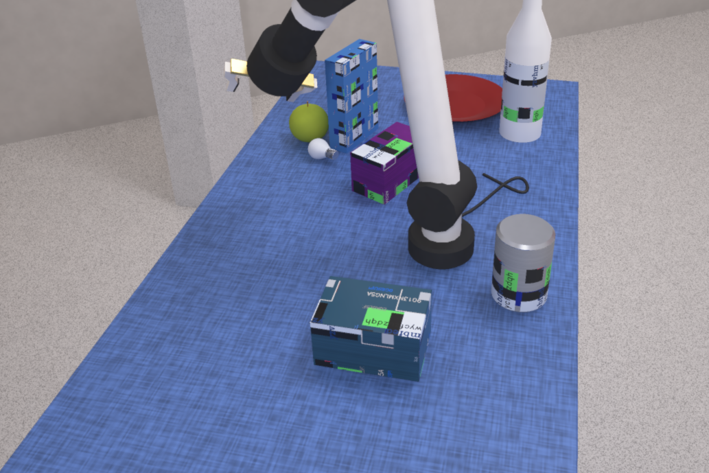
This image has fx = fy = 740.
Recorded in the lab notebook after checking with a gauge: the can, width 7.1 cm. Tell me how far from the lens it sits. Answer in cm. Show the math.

Physical size ≈ 7.1 cm, as given
Endpoints: (494, 260), (551, 265)
Size in pixels = √((551 - 494)² + (265 - 260)²) = 57 px
Depth = focal length × physical size / size in pixels = 740 × 7.1 / 57 = 92.2 cm
